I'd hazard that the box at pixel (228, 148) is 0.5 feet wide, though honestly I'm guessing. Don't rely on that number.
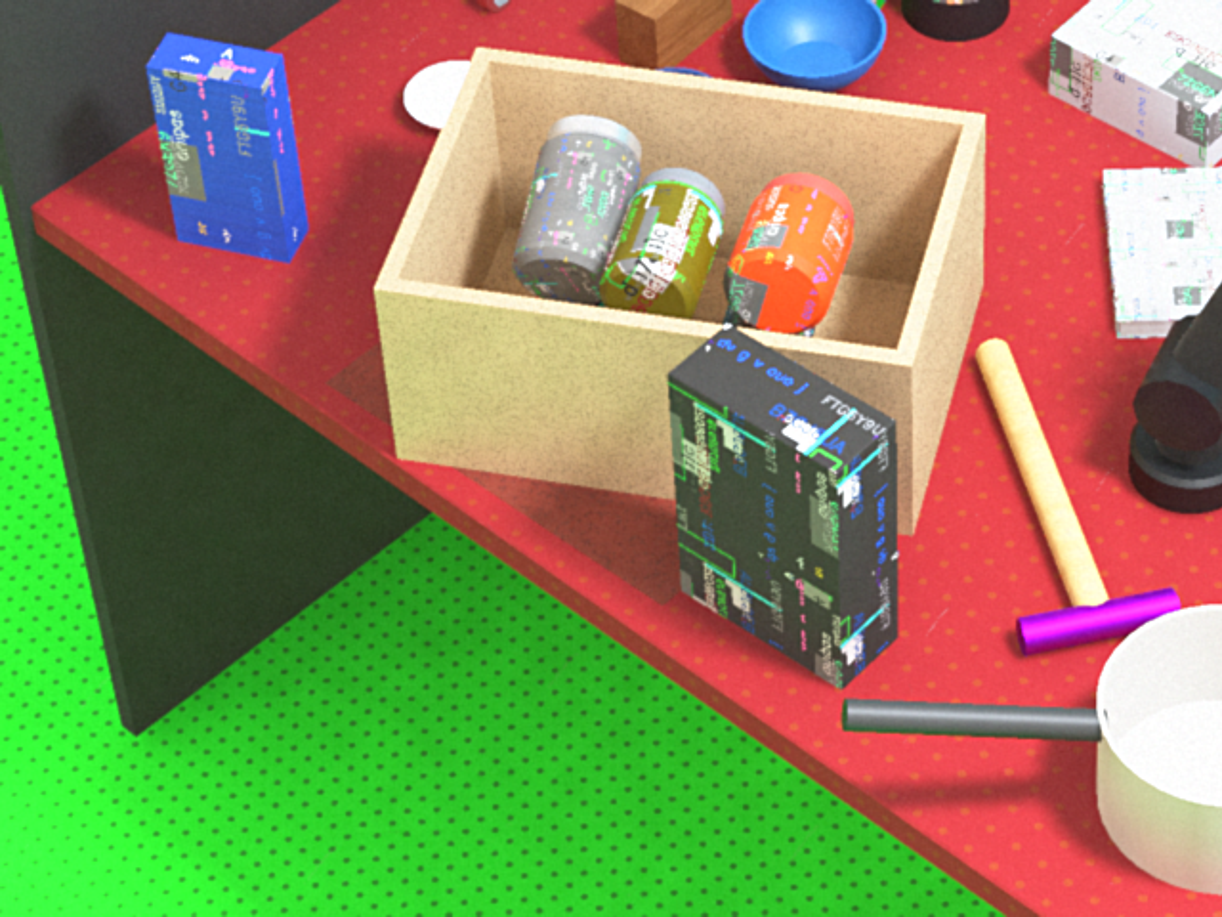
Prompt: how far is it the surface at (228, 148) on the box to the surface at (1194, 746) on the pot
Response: 2.8 feet

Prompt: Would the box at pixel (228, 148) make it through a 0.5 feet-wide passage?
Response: yes

